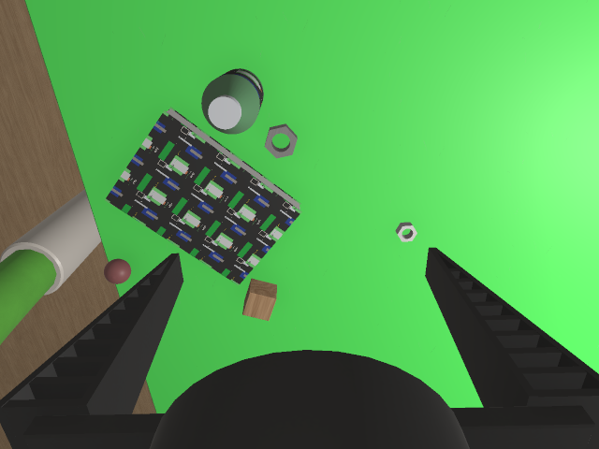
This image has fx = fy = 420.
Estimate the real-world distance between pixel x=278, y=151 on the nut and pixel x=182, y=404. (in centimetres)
A string stretched from pixel x=278, y=151 on the nut to pixel x=182, y=404 would measure 49.5 cm.
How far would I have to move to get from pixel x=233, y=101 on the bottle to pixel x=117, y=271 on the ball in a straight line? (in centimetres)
Taking depth into account, pixel x=233, y=101 on the bottle and pixel x=117, y=271 on the ball are 34.5 cm apart.
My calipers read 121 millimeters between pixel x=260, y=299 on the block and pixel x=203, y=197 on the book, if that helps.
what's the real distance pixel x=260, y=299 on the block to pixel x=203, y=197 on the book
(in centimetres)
Measured in 3D, the distance from pixel x=260, y=299 on the block to pixel x=203, y=197 on the book is 12.1 cm.
